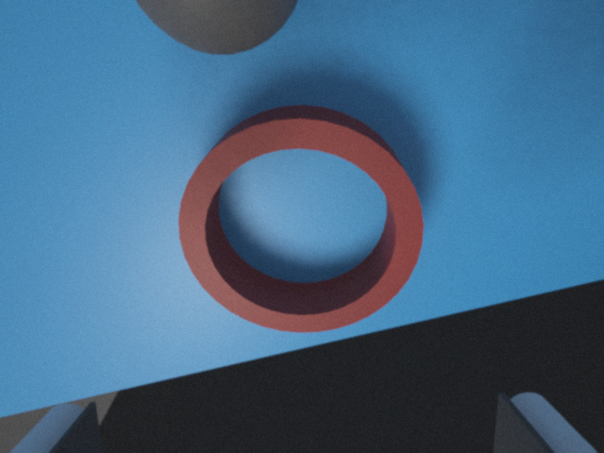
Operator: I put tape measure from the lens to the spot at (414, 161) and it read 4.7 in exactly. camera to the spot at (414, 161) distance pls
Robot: 4.7 in
